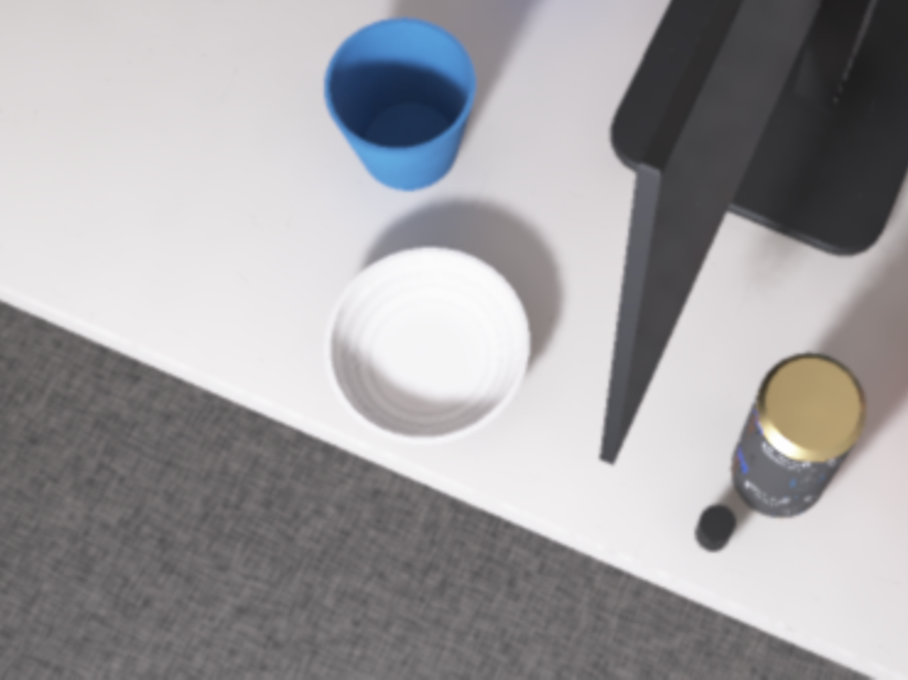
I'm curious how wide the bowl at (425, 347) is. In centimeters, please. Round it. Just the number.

11

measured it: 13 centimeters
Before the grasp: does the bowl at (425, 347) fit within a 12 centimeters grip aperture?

no

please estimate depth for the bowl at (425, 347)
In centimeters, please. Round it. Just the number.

121

